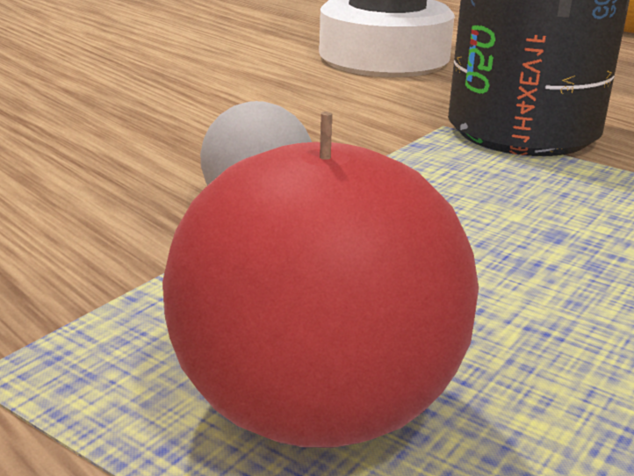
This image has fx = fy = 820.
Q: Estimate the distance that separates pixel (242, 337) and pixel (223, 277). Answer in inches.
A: roughly 0.5 inches
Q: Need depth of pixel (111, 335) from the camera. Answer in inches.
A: roughly 9.5 inches
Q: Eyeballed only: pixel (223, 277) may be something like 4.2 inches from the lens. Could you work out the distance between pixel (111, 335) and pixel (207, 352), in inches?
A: roughly 3.1 inches
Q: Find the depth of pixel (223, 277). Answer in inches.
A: roughly 6.6 inches
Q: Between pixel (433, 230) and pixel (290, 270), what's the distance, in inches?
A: roughly 1.3 inches
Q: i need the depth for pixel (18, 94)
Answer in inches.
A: roughly 17.7 inches
